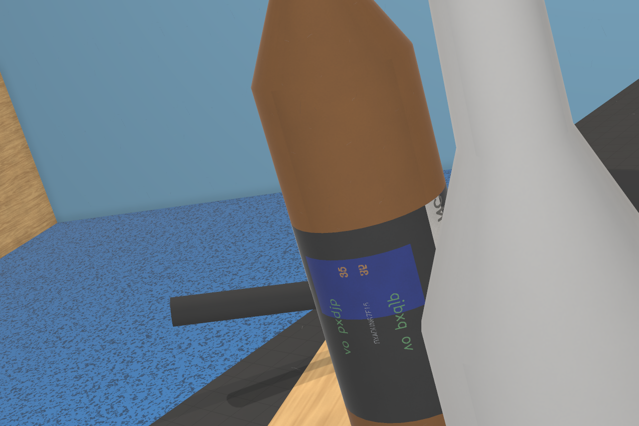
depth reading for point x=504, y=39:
23 cm.
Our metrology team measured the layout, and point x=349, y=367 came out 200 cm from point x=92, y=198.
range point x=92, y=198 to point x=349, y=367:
200 cm.
